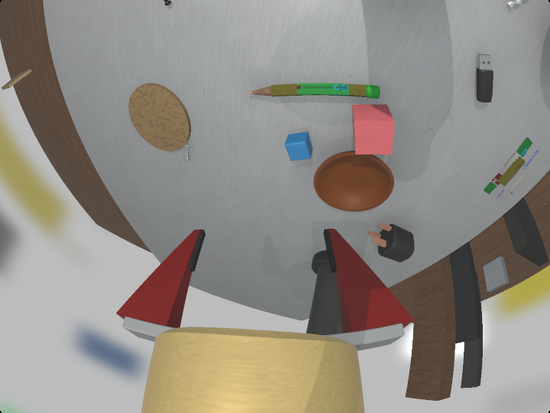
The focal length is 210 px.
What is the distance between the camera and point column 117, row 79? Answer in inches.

about 6.6 in

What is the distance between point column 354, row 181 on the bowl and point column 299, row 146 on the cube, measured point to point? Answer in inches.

about 2.9 in

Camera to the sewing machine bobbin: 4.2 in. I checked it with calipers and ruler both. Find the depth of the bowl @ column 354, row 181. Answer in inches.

about 8.2 in

